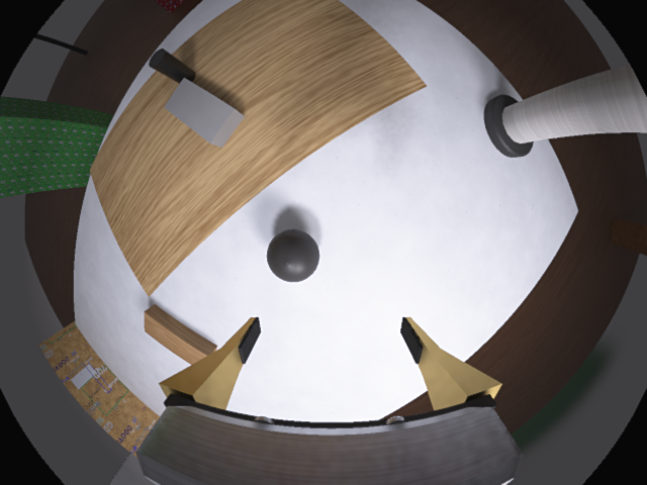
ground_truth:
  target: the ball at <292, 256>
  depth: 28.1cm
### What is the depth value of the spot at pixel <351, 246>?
About 35.1cm

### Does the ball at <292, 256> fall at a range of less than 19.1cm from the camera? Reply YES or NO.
NO

